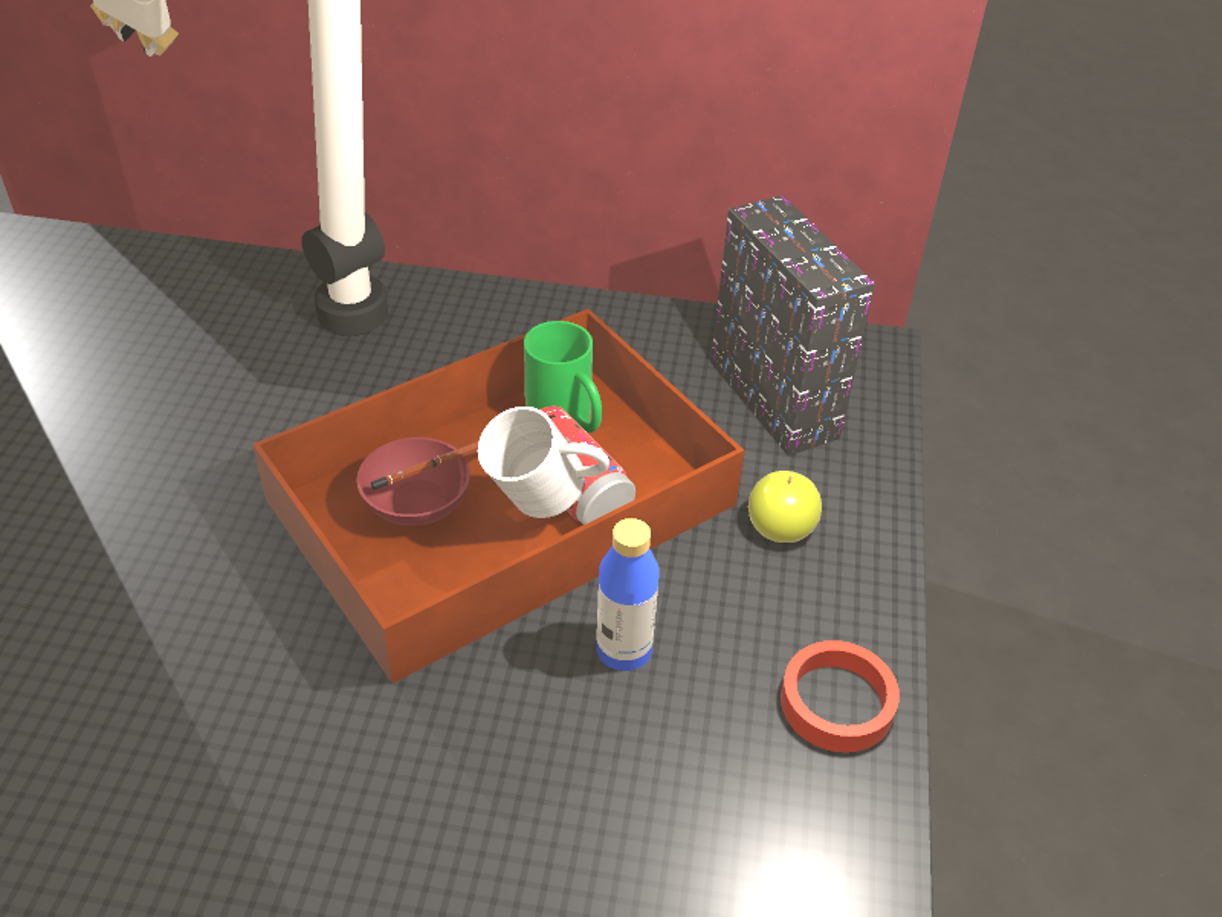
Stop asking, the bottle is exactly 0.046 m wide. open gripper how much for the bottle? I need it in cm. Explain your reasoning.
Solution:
Real size = 4.6 cm (from the question)
Answer: 4.6 cm
